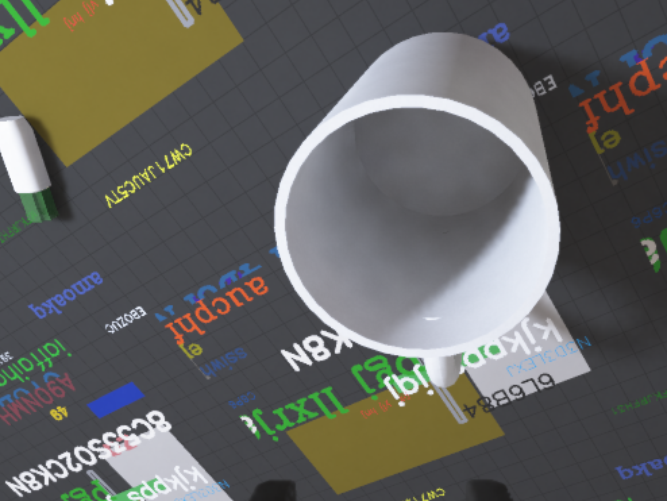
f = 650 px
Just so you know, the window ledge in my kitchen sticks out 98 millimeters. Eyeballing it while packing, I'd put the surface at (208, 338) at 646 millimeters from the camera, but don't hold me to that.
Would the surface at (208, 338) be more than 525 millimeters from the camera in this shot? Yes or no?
No
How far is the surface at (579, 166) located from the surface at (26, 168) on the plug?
About 244 millimeters
